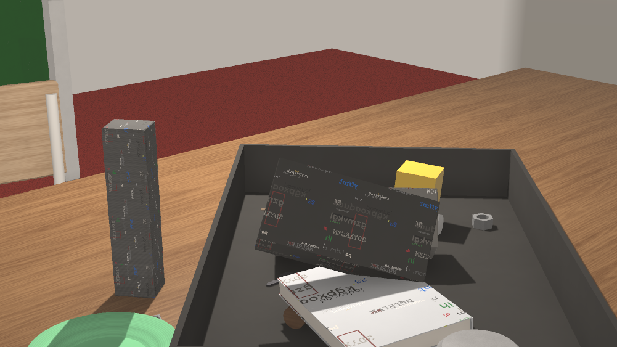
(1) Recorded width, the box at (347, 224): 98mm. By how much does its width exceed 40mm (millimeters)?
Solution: 58
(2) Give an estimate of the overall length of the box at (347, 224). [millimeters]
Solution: 174
